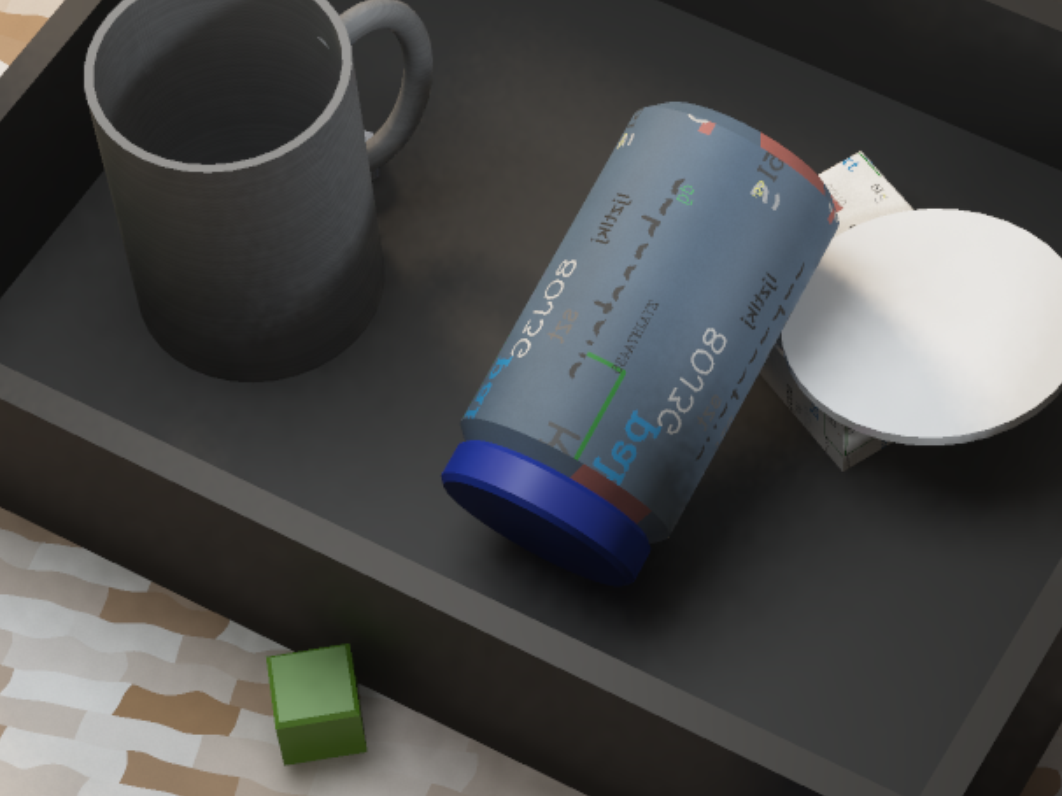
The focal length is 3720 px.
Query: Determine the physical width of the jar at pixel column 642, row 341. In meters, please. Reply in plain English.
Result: It measures about 0.073 meters.
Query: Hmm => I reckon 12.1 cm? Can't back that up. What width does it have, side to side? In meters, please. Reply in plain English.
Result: Just about 0.073 meters.
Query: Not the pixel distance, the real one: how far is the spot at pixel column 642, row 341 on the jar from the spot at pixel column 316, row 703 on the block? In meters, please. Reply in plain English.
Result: The distance is about 0.151 meters.
